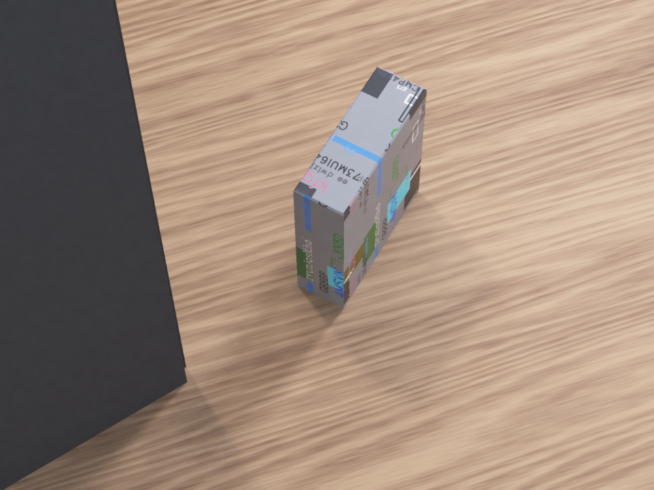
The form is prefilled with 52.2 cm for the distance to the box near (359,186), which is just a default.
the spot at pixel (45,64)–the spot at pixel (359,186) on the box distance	21.7 cm
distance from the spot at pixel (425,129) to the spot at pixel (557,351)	13.3 cm
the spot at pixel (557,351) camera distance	76.9 cm
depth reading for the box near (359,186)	70.9 cm
